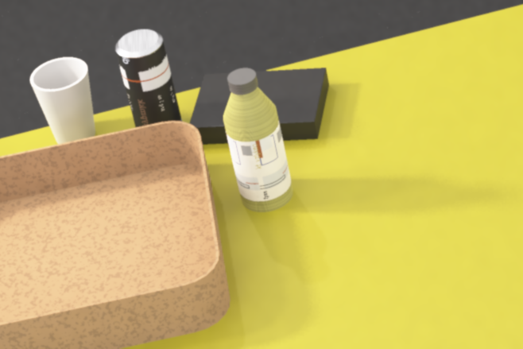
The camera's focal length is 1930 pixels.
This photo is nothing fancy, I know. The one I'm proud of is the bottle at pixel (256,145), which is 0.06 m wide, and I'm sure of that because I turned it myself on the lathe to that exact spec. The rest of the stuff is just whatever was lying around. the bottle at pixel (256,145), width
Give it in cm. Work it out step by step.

Physical size: about 6.0 cm (from the question)
Answer: 6.0 cm
